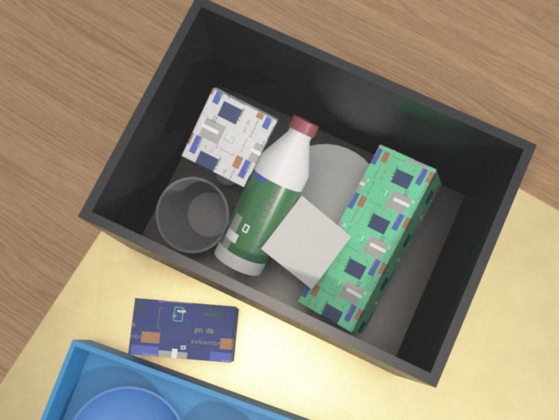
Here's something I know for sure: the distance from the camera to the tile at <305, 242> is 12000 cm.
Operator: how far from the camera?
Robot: I think there's been a mix-up: it looks like 73.1 cm, not 12000 cm.
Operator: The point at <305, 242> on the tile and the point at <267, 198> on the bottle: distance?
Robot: 6.7 cm
